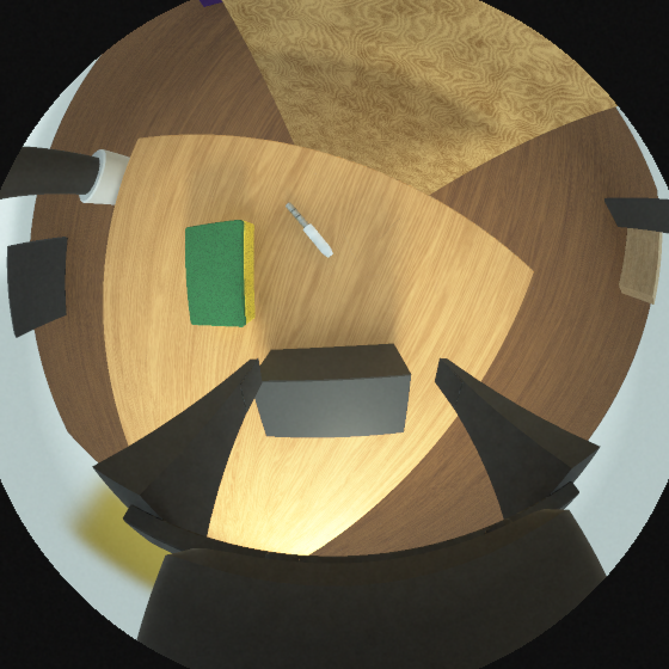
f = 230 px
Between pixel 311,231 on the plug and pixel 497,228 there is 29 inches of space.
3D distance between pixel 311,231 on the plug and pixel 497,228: 29 inches.
